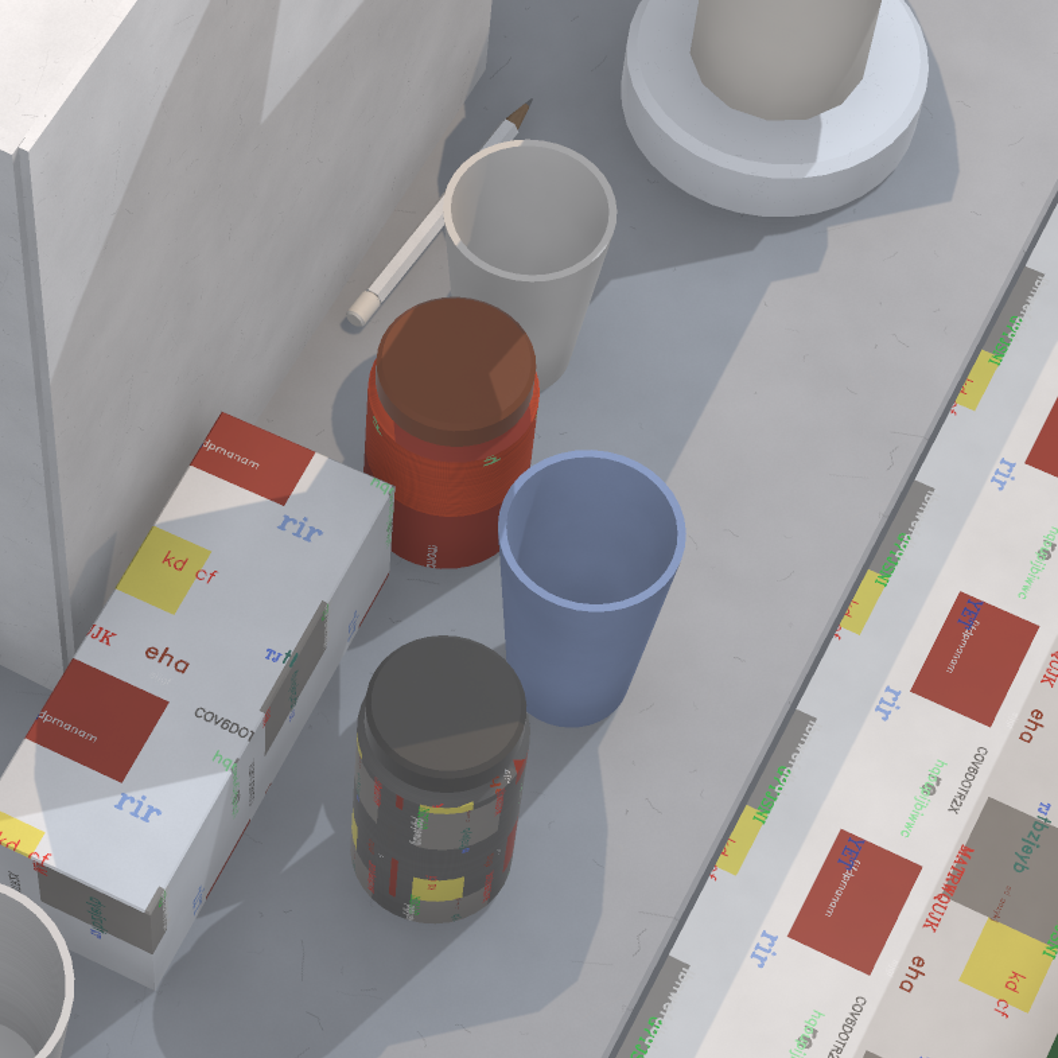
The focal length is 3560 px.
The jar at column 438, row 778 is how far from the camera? 1.21m.
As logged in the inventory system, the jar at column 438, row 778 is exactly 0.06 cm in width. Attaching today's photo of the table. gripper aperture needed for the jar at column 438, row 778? About 0.06m, going by the photo. Is 0.06 cm a typo?
